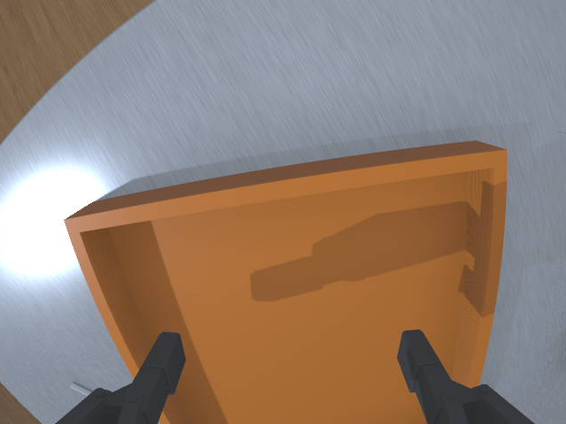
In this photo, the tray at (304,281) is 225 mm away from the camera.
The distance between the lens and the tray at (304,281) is 225 mm.
